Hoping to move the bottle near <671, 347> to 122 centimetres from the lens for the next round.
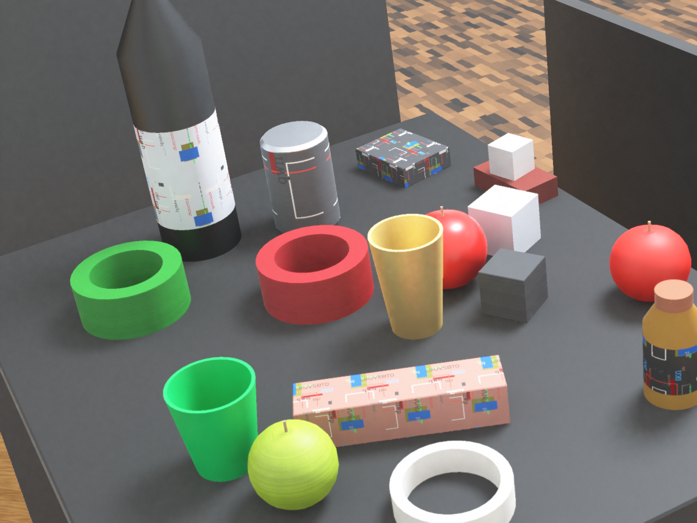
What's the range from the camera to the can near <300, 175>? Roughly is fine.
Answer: About 131 centimetres.
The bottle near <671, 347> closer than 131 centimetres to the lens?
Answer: Yep.
